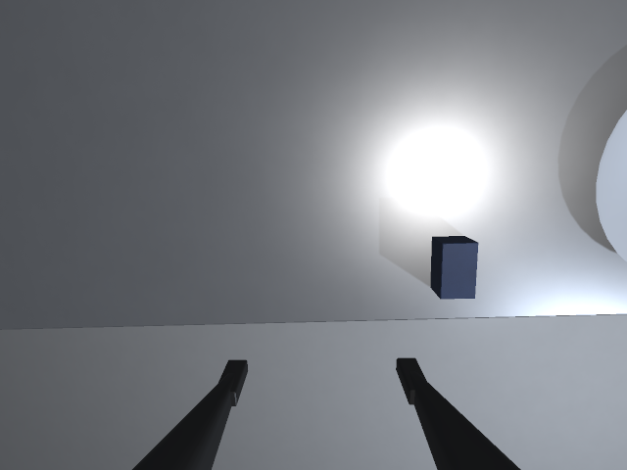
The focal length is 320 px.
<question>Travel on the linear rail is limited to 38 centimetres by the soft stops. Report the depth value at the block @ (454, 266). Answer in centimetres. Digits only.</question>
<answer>32</answer>
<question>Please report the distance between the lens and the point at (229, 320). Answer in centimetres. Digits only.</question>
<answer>38</answer>
